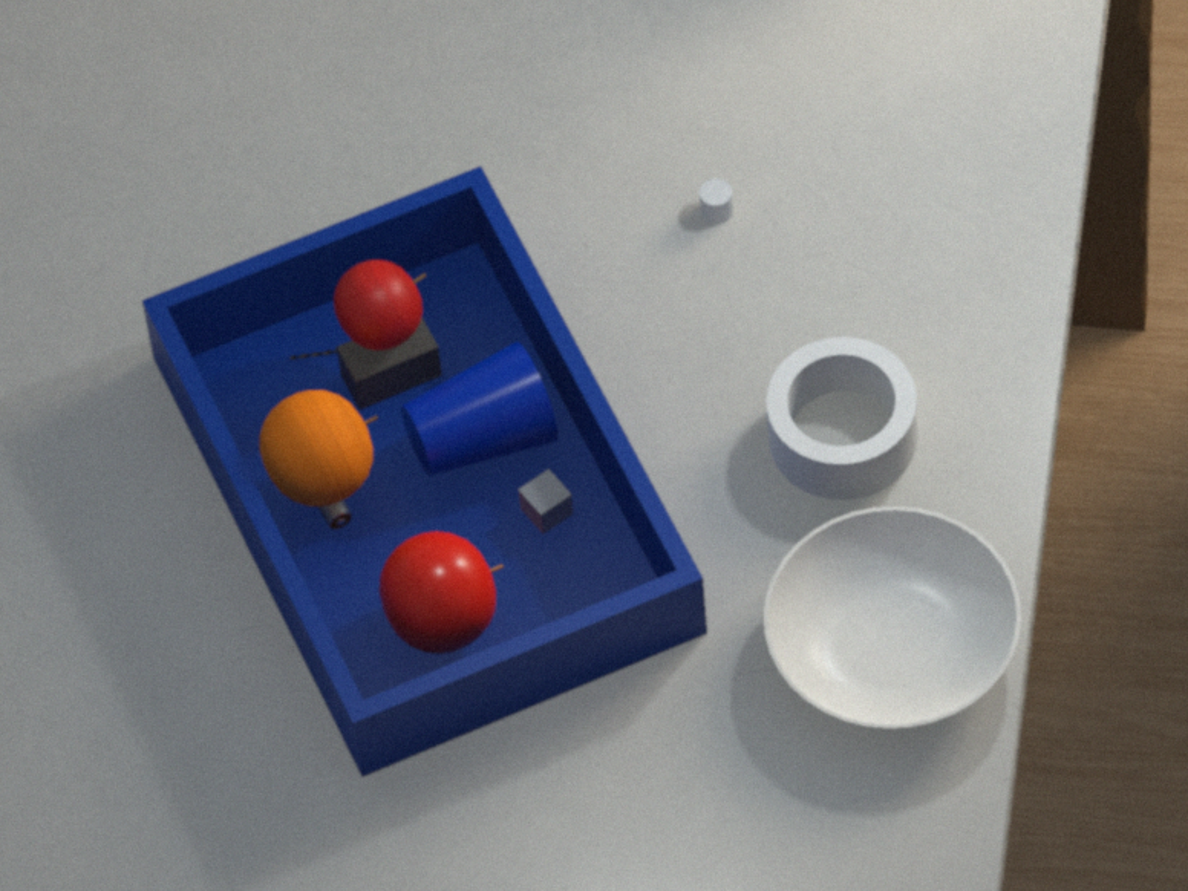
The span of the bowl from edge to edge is 0.18m.
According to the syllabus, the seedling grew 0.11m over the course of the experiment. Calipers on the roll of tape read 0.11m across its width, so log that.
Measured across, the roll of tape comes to 0.11m.
